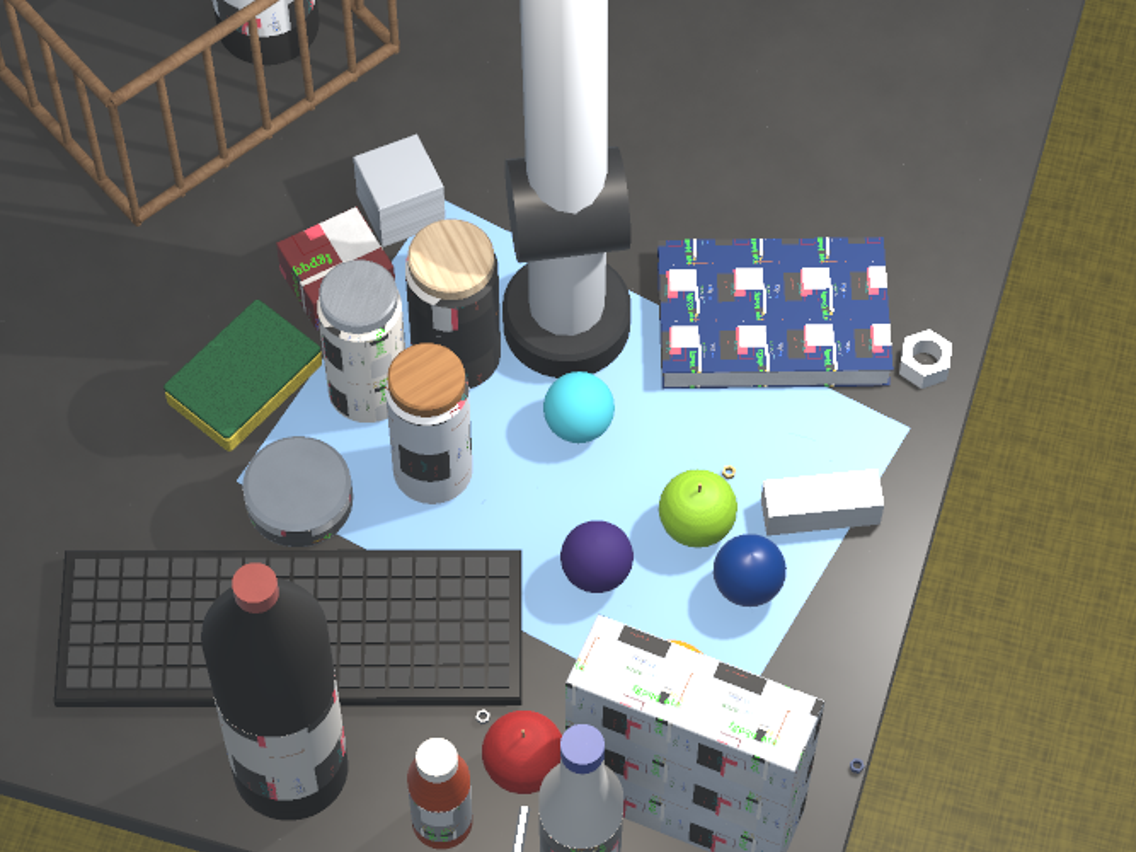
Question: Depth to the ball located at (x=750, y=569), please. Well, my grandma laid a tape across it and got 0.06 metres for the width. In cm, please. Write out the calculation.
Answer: Physical size = 6.0 cm (as stated)
Edge pixels: (714, 569), (786, 569)
Size in the image = 786 - 714 = 72 px
Focal length ~ 3060 px
Depth = focal length * physical size / size in the image = 3060 * 6.0 / 72 = 255.0 cm
